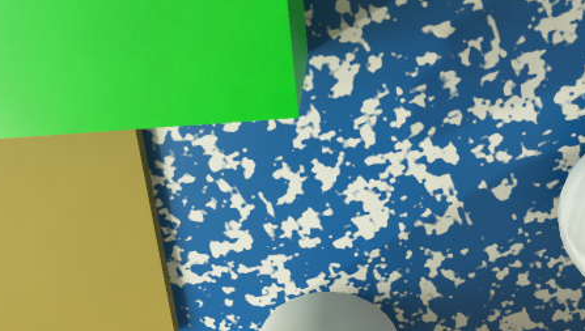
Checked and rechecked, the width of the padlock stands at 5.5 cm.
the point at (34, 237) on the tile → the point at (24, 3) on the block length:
11.8 cm
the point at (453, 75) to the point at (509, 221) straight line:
6.1 cm
